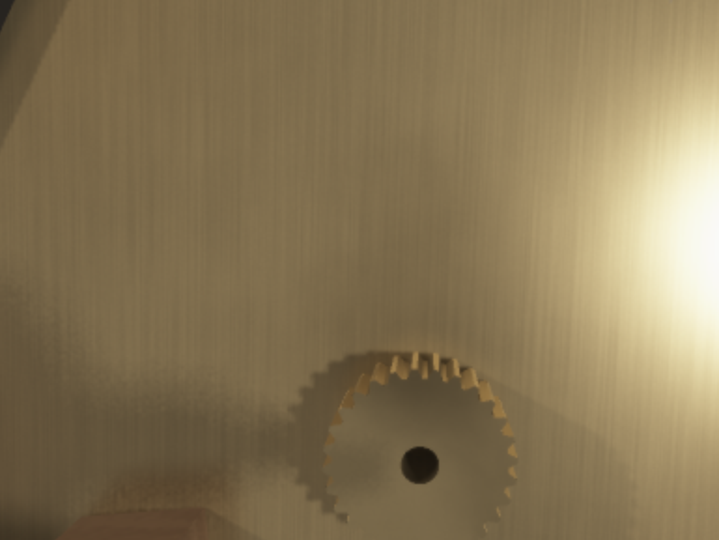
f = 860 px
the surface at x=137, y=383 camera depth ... 20 centimeters
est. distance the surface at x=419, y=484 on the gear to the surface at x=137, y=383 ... 7 centimeters
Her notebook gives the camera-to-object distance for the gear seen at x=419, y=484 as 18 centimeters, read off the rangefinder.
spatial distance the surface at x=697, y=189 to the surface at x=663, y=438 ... 6 centimeters
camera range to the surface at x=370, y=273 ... 20 centimeters
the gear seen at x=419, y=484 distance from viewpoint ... 18 centimeters
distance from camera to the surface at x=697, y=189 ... 19 centimeters
